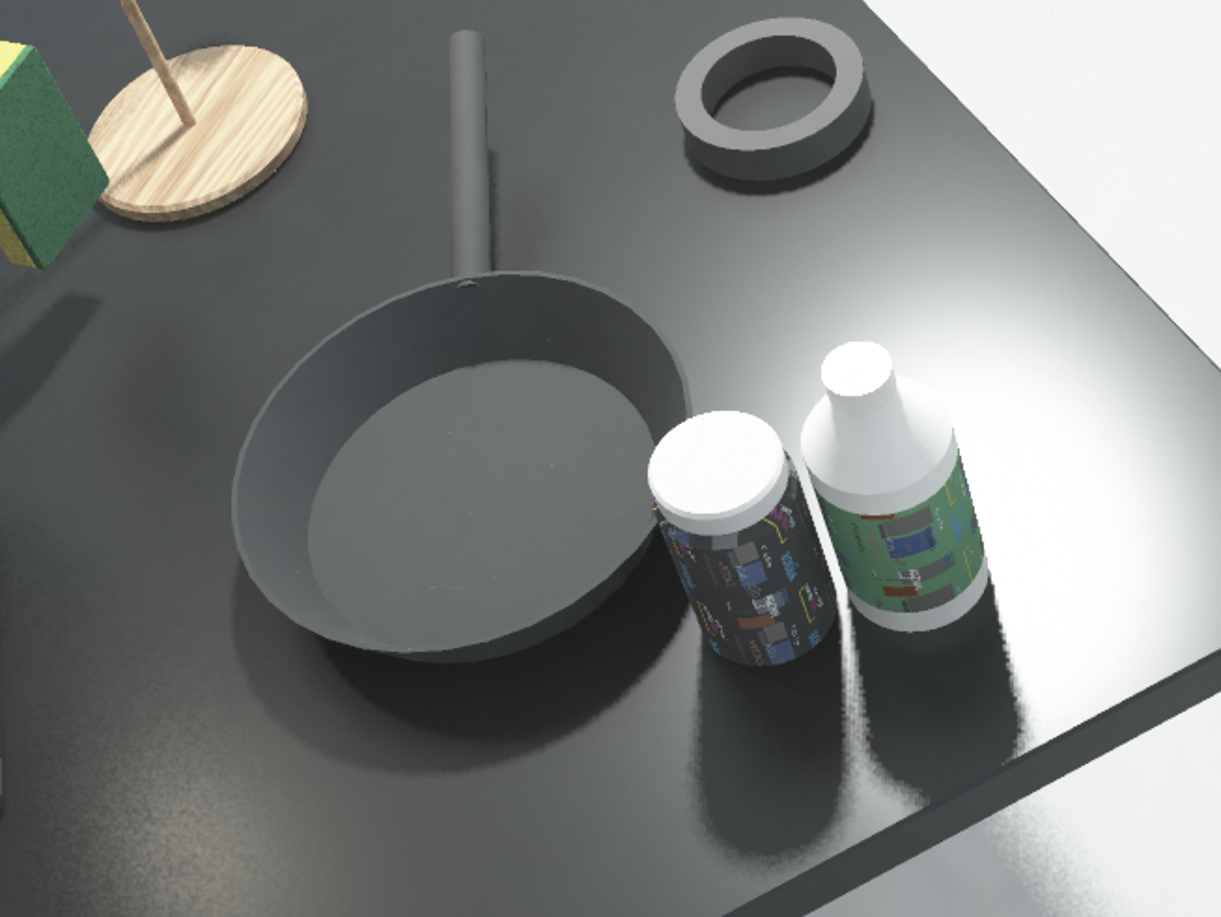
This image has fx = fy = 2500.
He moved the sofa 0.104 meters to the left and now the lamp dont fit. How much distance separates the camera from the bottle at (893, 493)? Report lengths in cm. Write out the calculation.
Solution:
Real size ≈ 6.4 cm
Opposite edges: (820, 509), (962, 462)
Apparent size = √((962 − 820)² + (509 − 462)²) = 150 px
Distance from the camera = focal length × real size / apparent size = 2500 × 6.4 / 150 = 106.7 cm
